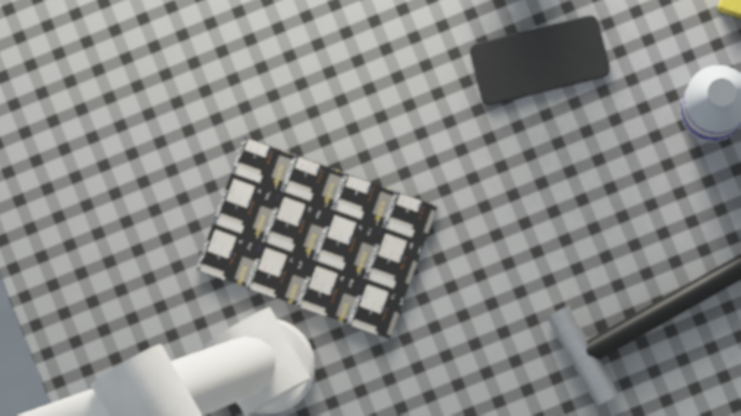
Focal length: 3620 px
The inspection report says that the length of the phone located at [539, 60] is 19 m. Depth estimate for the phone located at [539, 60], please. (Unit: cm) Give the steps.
19 m can't be right, so I'll go by the picture.
True size ≈ 14.4 cm
Edge pixels: (476, 76), (604, 44)
Apparent size = √((604 - 476)² + (76 - 44)²) = 132 px
Distance = focal length × true size / apparent size = 3620 × 14.4 / 132 = 394.9 cm
